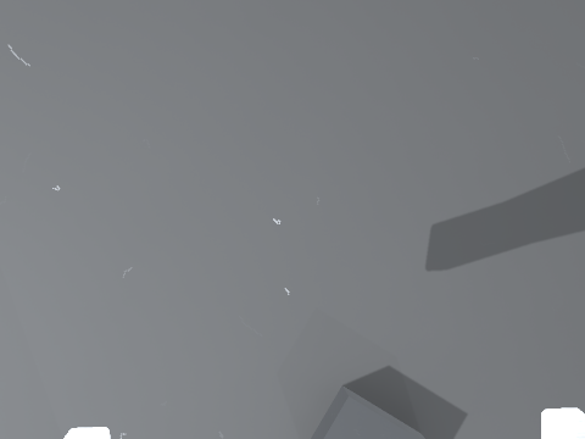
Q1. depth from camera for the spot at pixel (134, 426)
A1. Maybe 19.2 cm.

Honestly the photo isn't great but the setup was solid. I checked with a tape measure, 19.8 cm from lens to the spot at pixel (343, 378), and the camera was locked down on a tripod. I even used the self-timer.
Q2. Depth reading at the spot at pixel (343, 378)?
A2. That's 19.8 cm.

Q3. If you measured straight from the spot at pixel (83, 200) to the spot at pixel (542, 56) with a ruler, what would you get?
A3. Straight line: 18.9 cm.

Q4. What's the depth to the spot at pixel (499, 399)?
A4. That's 20.2 cm.

